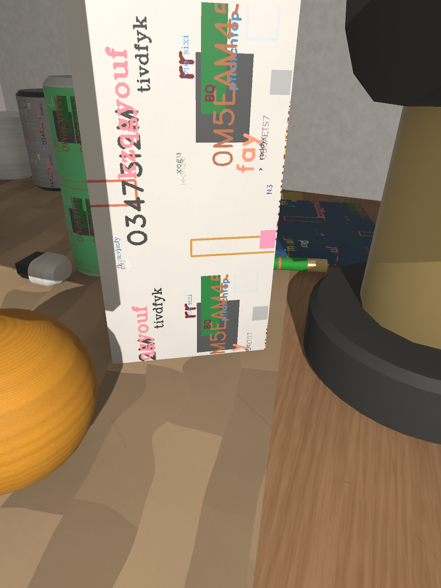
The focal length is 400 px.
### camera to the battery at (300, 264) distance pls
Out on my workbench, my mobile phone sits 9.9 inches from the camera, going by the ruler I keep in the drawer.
12.5 inches

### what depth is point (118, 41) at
5.8 inches

